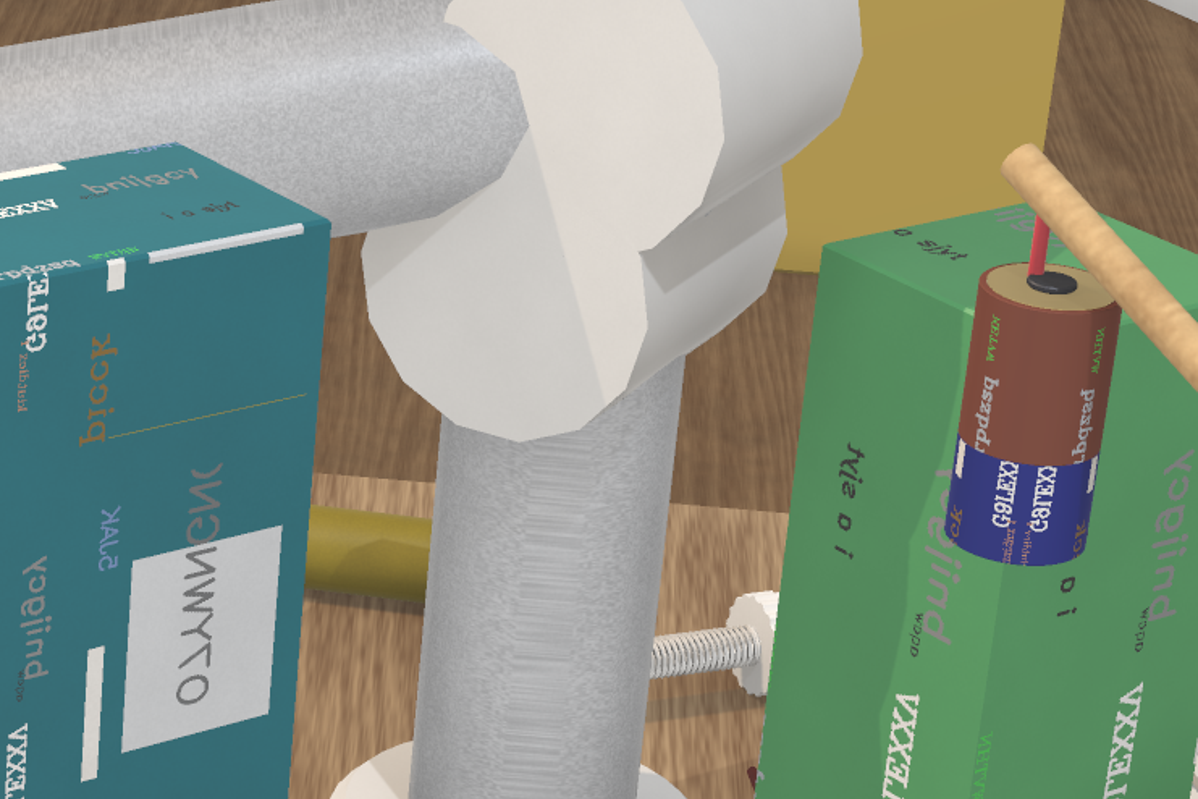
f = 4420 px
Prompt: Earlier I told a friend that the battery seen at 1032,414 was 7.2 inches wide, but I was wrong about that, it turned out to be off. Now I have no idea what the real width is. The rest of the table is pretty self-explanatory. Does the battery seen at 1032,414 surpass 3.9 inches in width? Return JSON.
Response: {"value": false}

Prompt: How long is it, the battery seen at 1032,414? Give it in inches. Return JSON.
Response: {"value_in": 2.2}

